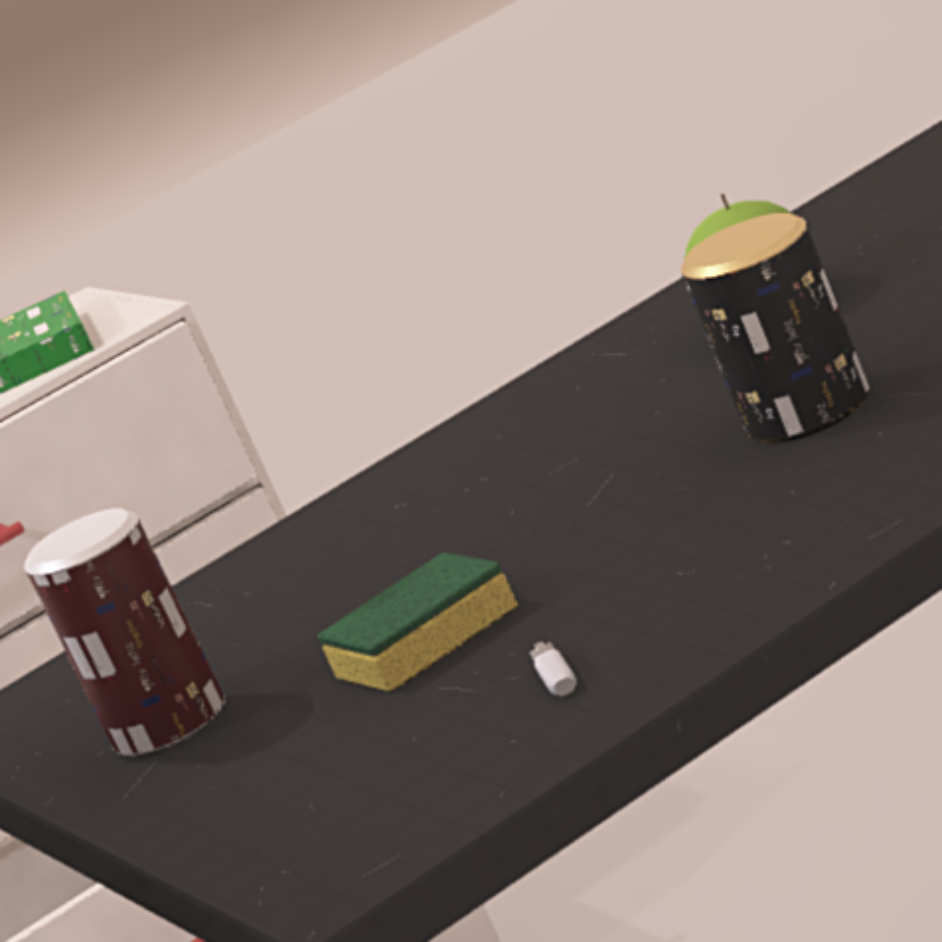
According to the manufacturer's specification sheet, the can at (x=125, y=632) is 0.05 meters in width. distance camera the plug 1.23 meters.
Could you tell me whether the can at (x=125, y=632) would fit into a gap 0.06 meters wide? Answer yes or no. Yes.
